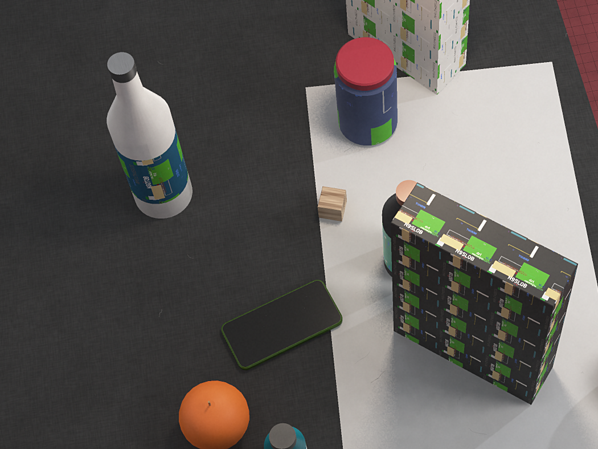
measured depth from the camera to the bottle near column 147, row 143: 1.63 metres
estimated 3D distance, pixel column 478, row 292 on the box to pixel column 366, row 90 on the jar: 0.36 metres
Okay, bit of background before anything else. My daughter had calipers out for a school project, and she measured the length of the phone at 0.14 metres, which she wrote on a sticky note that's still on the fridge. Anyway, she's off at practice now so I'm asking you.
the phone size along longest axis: 0.14 metres
